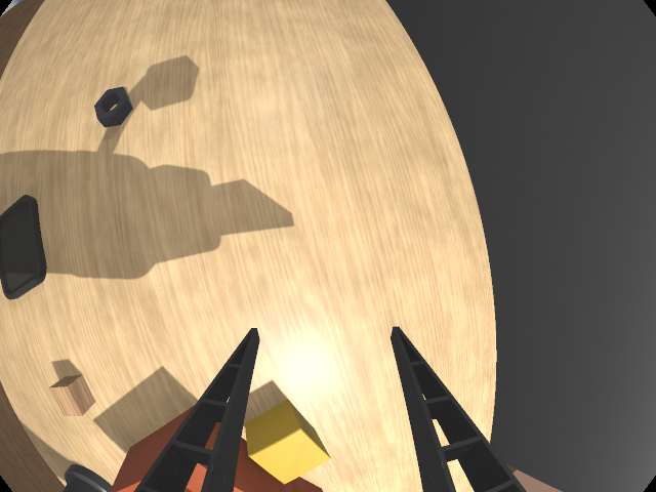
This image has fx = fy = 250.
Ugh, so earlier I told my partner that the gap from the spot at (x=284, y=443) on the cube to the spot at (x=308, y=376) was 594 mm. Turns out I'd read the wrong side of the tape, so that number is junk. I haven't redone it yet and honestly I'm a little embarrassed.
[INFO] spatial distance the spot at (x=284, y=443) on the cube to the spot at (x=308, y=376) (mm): 77
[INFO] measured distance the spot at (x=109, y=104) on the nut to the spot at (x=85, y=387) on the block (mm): 305
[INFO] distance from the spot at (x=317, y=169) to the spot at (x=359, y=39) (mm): 244
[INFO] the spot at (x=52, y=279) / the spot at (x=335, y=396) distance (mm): 336
